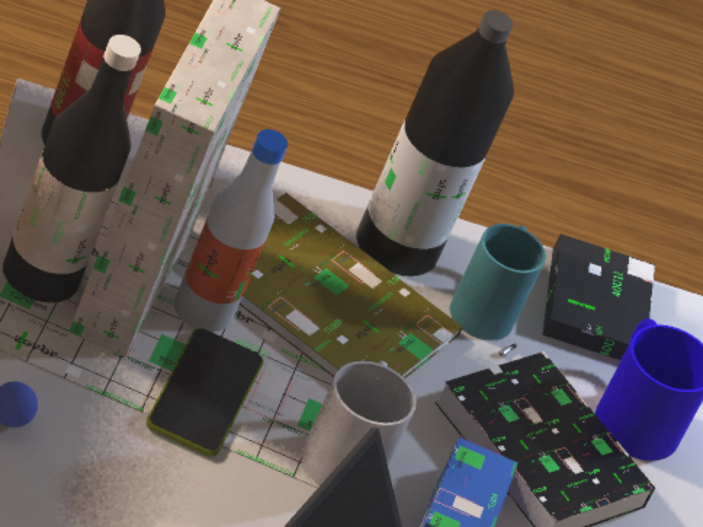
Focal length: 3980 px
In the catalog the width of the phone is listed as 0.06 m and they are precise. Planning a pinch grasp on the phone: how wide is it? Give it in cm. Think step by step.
True size ~ 6.0 cm (as stated)
No estimate is needed, so the answer is 6.0 cm.
